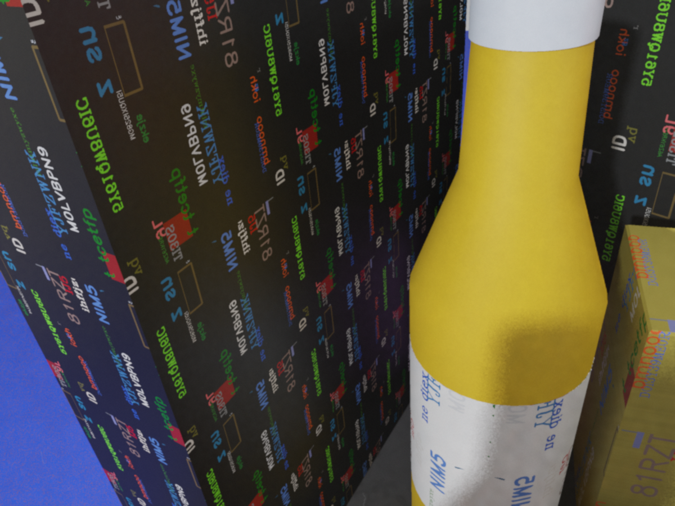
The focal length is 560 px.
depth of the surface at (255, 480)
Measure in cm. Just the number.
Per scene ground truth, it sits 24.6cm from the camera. 24.6
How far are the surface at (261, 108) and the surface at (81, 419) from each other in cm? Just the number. 15.9
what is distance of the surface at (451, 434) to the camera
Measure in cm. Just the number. 24.3
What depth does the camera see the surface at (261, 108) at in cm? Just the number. 19
